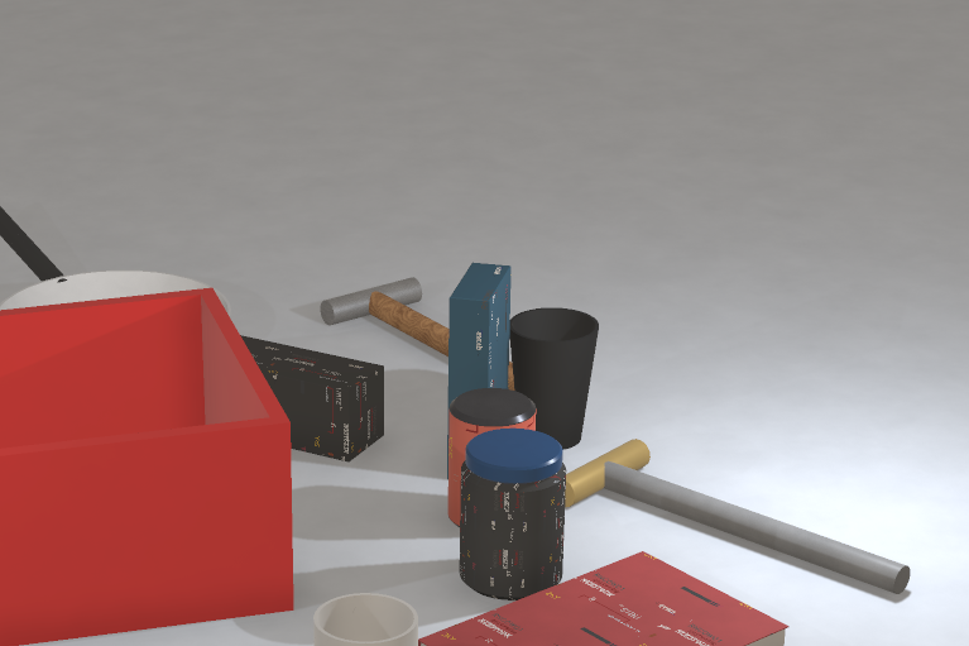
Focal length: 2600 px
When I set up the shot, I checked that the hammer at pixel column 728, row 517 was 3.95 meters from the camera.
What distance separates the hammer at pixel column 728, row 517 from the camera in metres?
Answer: 3.95 meters
